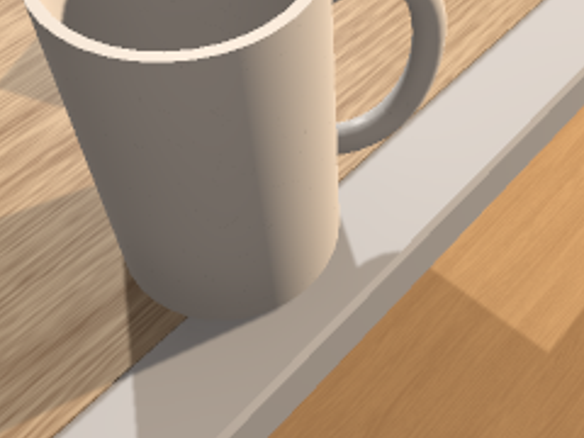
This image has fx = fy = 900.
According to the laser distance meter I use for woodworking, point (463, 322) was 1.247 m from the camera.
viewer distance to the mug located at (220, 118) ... 0.244 m.
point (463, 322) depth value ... 1.247 m.
